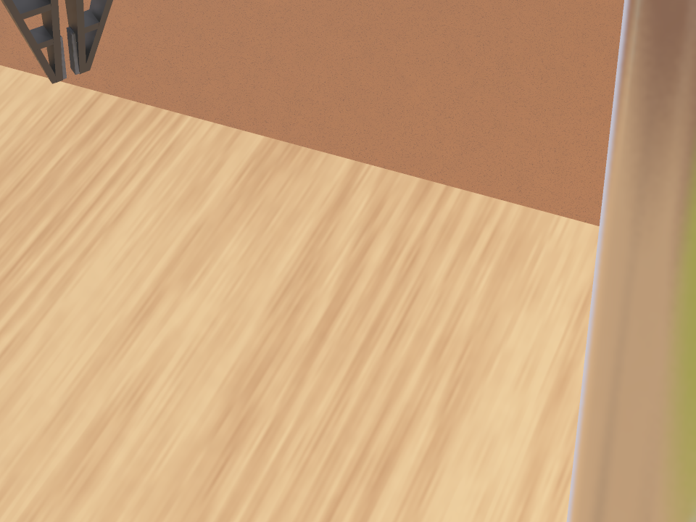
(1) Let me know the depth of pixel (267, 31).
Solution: Around 262.8 cm.
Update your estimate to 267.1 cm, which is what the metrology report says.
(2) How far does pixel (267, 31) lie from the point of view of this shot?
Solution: You said it's 267.1 cm.
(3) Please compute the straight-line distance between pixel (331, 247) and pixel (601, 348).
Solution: It comes to 68.4 cm.
